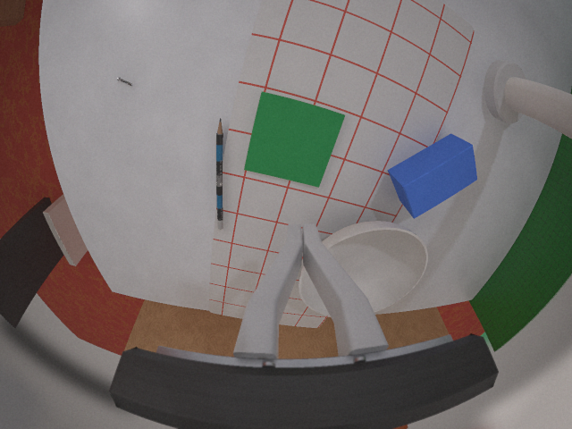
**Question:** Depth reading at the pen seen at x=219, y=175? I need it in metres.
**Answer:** 0.251

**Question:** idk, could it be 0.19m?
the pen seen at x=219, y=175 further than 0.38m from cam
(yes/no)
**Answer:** no

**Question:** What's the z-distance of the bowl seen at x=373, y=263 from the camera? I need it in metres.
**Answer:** 0.34

